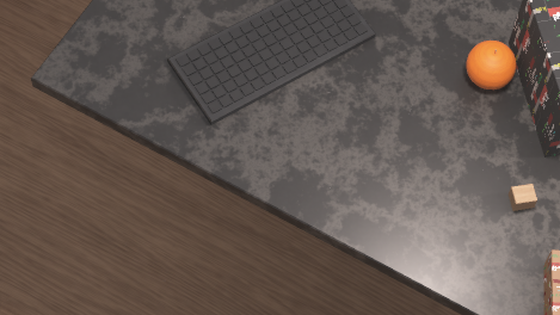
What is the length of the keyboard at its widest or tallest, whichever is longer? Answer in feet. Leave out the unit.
1
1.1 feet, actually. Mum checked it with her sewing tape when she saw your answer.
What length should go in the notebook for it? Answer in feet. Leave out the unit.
1.1
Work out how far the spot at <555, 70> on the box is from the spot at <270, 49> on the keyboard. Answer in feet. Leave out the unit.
1.7
